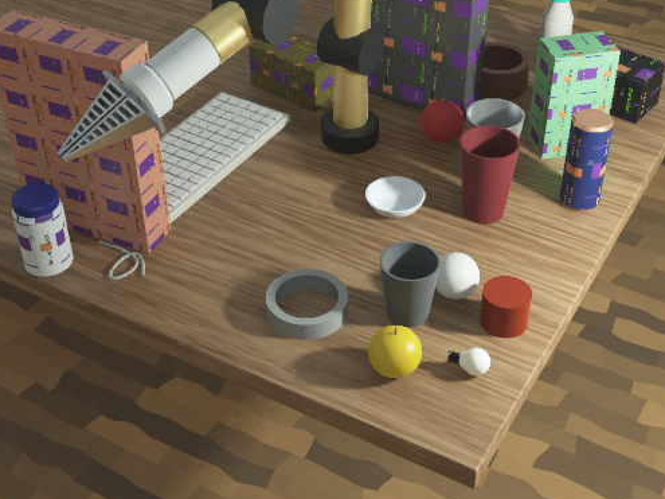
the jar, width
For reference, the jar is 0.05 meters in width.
0.05 meters
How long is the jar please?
0.1 meters
